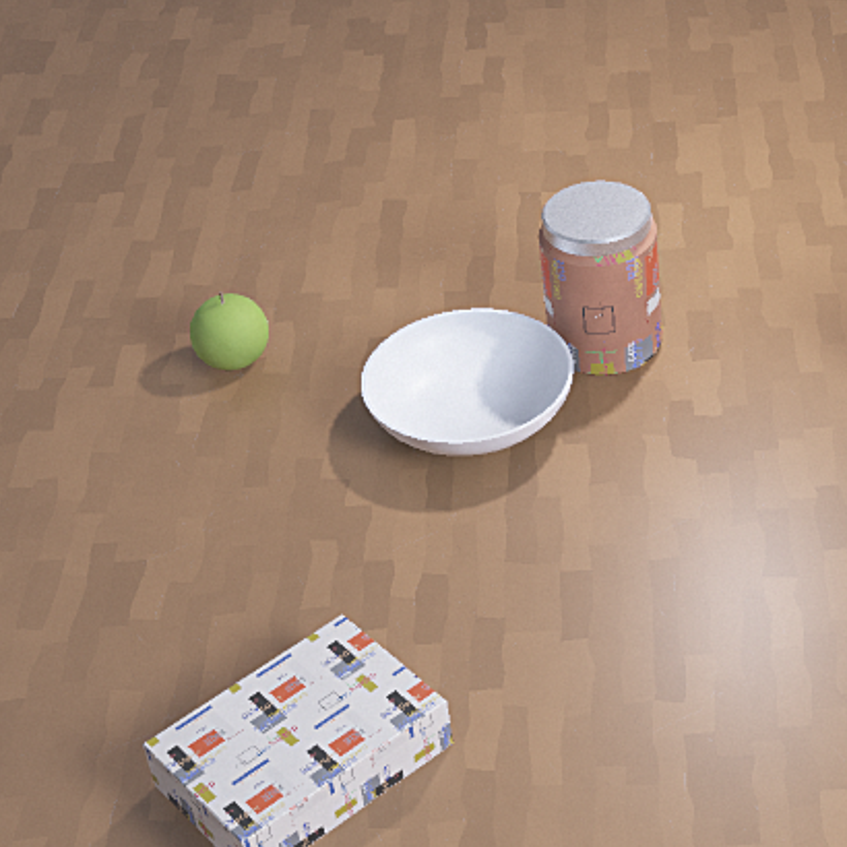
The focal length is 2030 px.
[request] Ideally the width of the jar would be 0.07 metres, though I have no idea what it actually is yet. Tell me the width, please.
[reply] 0.09 metres
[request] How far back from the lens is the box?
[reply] 1.24 metres
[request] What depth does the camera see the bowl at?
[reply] 1.56 metres
